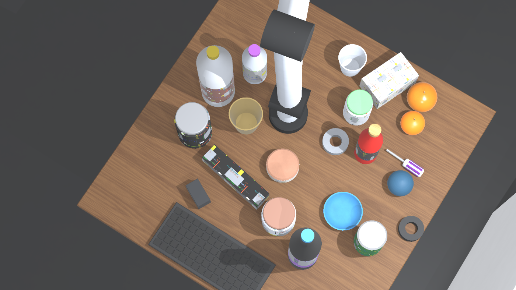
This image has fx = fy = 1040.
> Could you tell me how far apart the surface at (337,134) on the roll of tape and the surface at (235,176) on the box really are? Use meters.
0.29
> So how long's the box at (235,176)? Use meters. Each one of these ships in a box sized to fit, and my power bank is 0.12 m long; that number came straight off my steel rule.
0.19
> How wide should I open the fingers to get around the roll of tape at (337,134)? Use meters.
0.07
